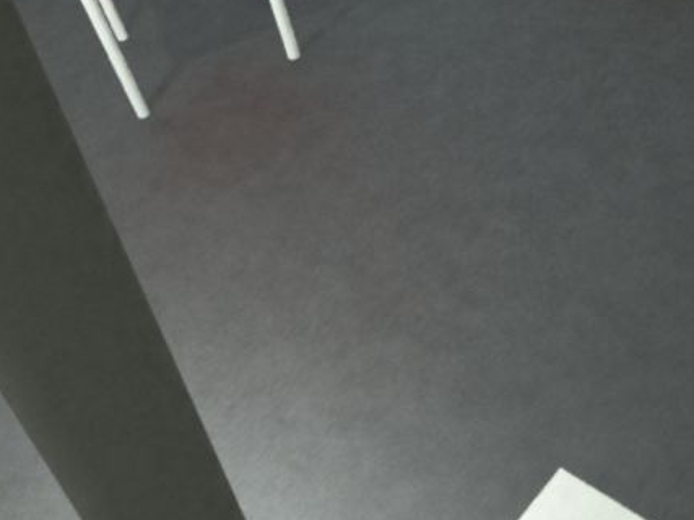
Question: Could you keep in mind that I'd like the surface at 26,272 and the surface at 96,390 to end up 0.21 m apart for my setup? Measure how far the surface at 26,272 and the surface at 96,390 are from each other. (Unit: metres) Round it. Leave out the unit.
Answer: 0.04

